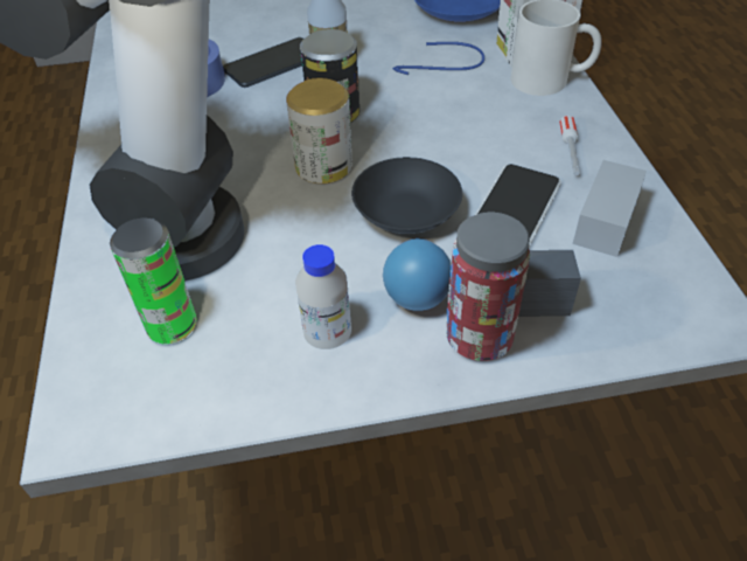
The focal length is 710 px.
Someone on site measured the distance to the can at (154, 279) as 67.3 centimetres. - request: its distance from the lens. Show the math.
Distance: about 67.3 cm (given)
There's nothing to calculate: the depth is 67.3 cm.
